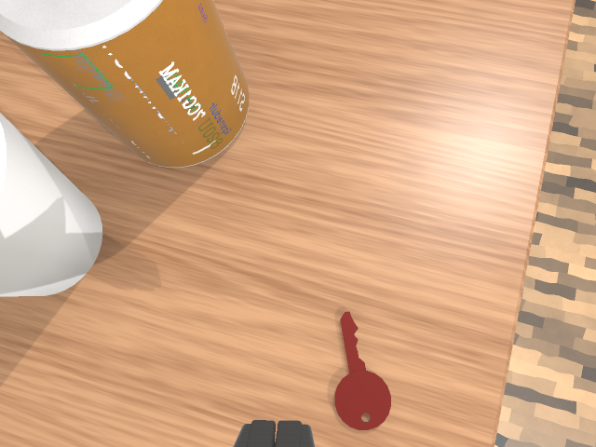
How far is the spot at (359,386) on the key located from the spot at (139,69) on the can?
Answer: 6.3 inches.
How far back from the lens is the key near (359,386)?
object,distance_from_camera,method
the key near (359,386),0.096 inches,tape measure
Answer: It looks closer to 8.7 inches, so I'd double-check that 0.096 inches.
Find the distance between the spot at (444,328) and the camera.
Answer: 8.9 inches.
